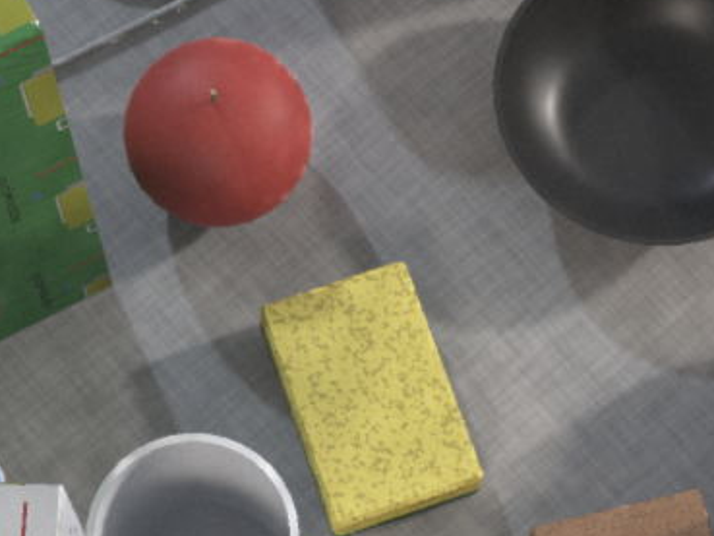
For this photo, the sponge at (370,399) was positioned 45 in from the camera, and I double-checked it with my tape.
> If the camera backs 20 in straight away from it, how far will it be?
Going by the figure you gave, it's 65 in.
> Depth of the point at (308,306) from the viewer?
46 in.
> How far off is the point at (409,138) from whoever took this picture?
It's 48 in away.
